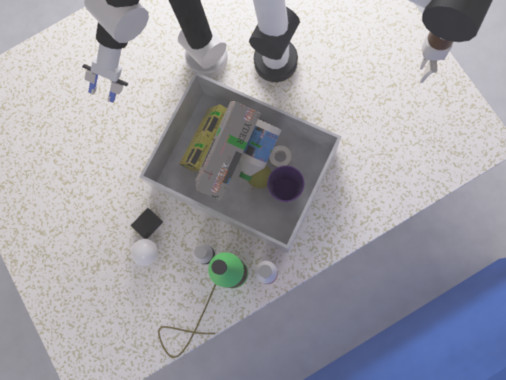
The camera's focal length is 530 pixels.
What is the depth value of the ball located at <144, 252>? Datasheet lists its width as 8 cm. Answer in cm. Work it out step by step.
True size ~ 8.0 cm (from the question)
Endpoints: (131, 252), (157, 252)
Apparent size = 157 - 131 = 26 px
Distance from the camera = focal length * true size / apparent size = 530 * 8.0 / 26 = 163.1 cm
